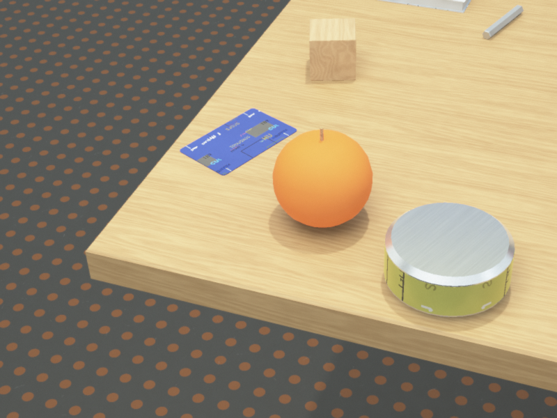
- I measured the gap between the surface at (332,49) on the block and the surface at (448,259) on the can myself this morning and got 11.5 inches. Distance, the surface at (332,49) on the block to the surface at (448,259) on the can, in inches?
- 11.5 inches, going by the figure you gave.
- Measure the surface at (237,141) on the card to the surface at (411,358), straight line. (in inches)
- 45.6 inches
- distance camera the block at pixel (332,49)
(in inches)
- 33.9 inches from the camera.
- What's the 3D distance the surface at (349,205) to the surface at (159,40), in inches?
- 91.7 inches
